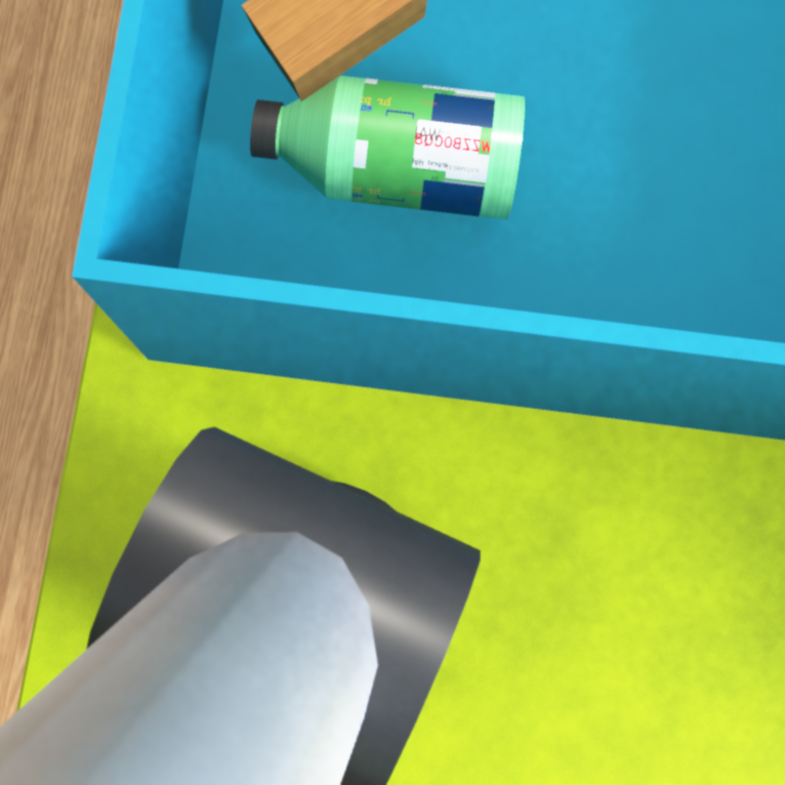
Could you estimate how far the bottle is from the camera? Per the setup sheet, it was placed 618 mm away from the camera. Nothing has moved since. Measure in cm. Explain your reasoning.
Distance from the camera: about 61.8 cm, as given
No estimate is needed, so the answer is 61.8 cm.
